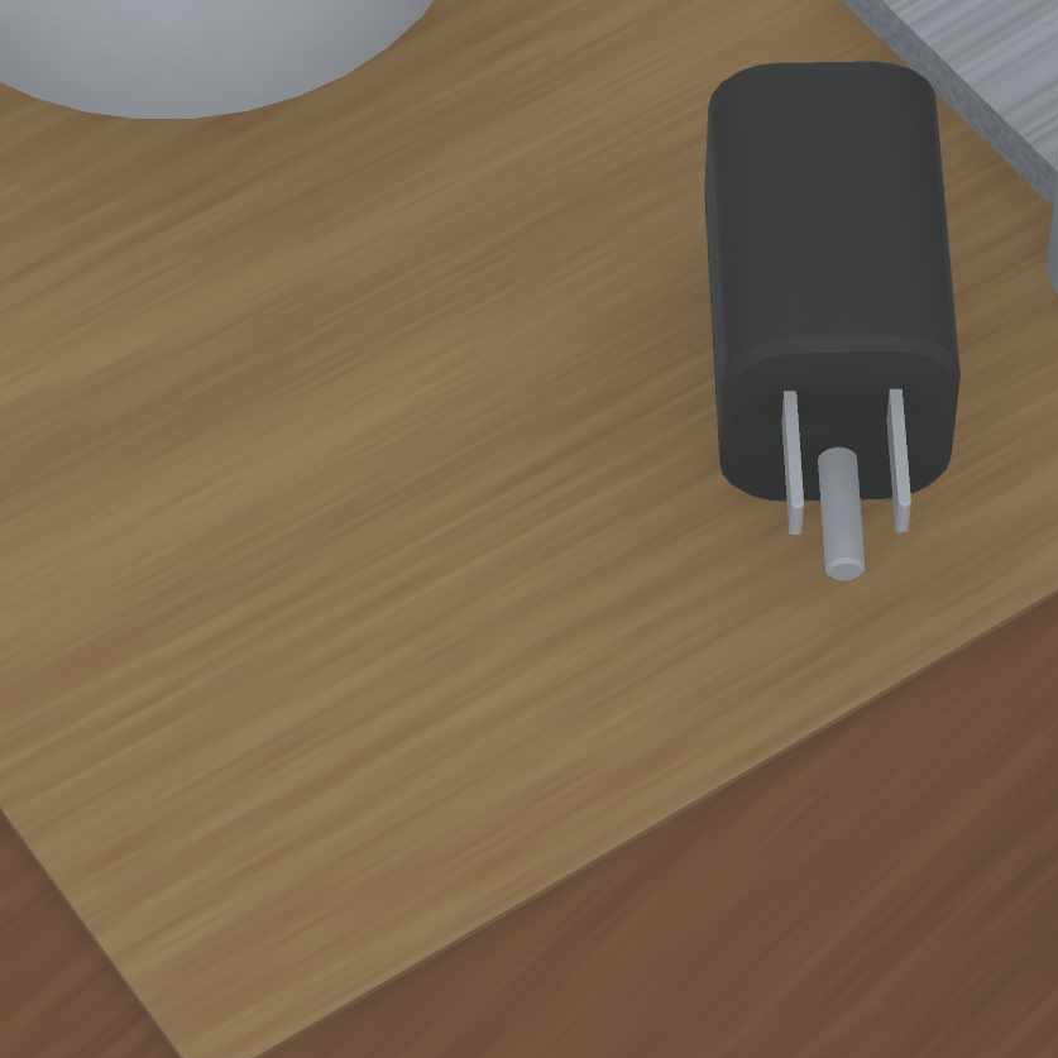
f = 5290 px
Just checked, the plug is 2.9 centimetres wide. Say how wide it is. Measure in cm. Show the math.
Real size = 2.9 cm (from the question)
There's nothing to calculate: the width is 2.9 cm.
